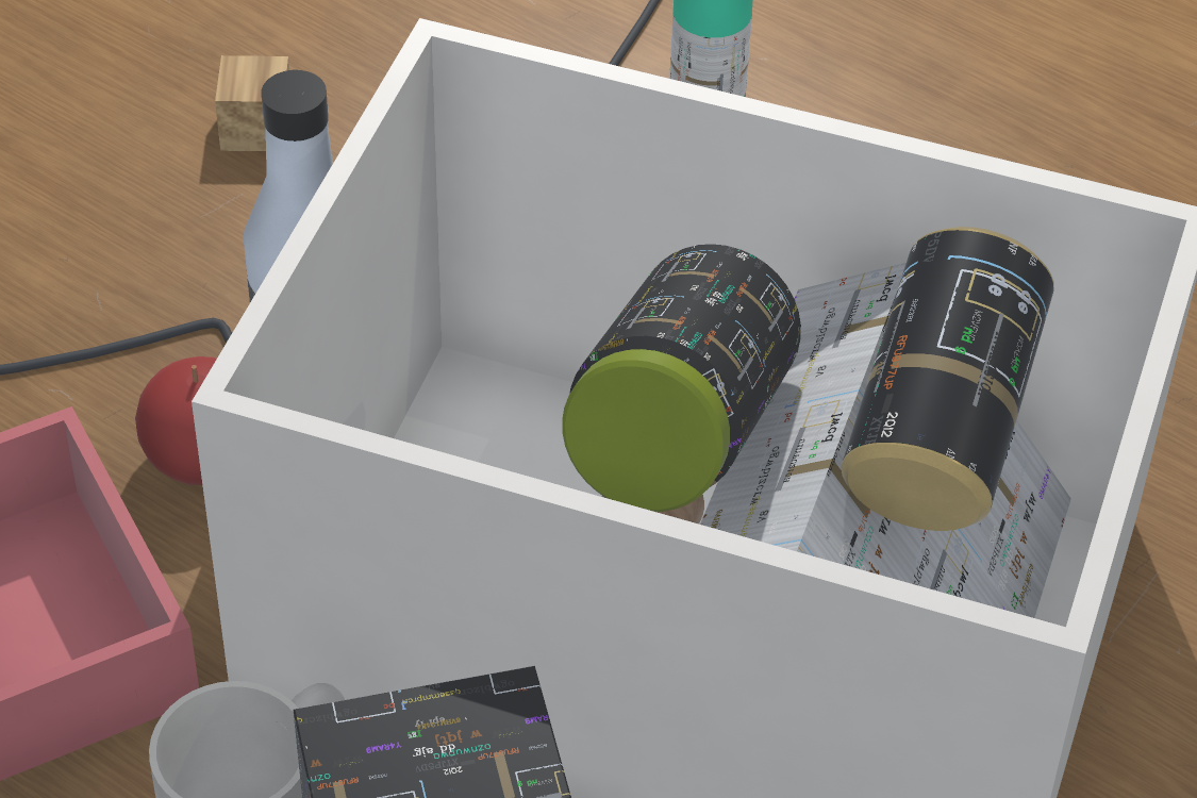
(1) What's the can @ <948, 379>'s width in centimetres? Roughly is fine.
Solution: 6 cm.
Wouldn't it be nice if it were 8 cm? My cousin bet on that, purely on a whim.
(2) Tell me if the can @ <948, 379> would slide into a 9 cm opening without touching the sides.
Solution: Yes.
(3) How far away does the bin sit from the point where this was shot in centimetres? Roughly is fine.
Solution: 139 cm.
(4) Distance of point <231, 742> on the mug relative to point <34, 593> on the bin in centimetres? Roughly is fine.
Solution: 19 cm.
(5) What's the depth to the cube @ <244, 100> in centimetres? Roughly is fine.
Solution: 158 cm.
